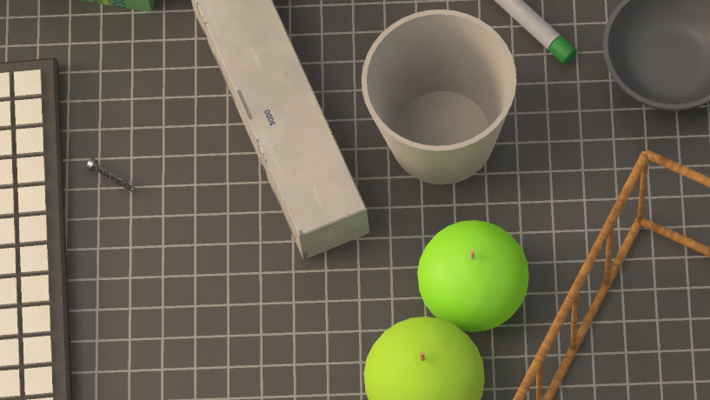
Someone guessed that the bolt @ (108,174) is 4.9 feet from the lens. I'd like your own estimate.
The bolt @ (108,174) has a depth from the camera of 6 feet.
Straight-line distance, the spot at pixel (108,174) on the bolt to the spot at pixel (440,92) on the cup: 0.7 feet.
